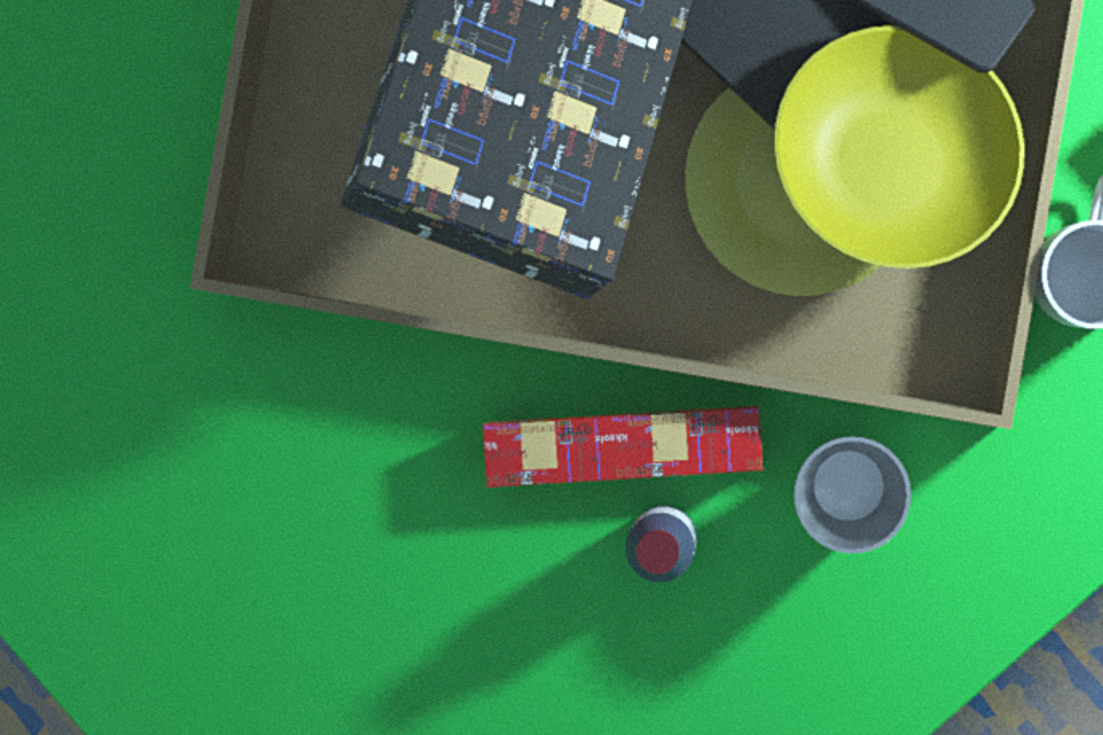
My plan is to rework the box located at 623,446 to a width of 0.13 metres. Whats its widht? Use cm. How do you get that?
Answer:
Depth ≈ 186.7 cm
Opposite edges: (620, 413), (624, 478)
Apparent size = sqrt((624 - 620)^2 + (478 - 413)^2) = 65 px
Focal length ≈ 2550 px
Physical size = depth * apparent size / focal length = 186.7 * 65 / 2550 = 4.8 cm
